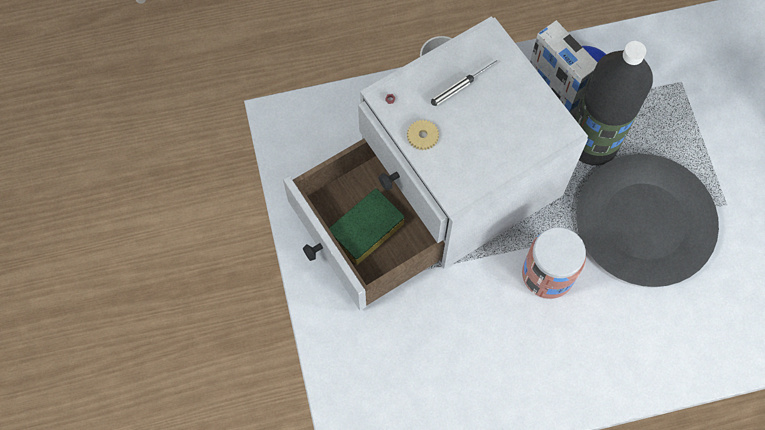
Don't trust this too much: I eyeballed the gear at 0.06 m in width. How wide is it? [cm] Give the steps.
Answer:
Distance ≈ 149.4 cm
Edges: (407, 134), (438, 134)
Apparent size = 438 − 407 = 31 px
Focal length ≈ 1020 px
Actual size = distance × apparent size ÷ focal length = 149.4 × 31 ÷ 1020 = 4.5 cm
